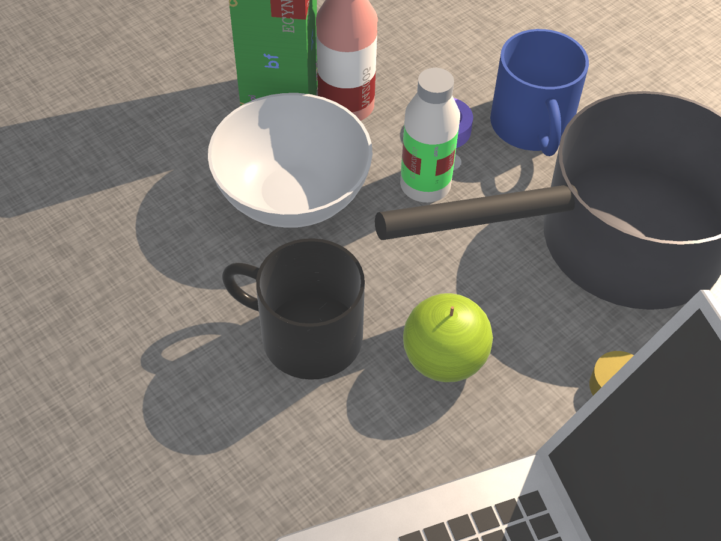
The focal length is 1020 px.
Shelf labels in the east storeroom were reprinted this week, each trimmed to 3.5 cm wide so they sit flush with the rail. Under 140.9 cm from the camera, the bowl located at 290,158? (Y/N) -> Y
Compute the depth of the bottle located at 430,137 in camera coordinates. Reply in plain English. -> 87.5 cm or so.
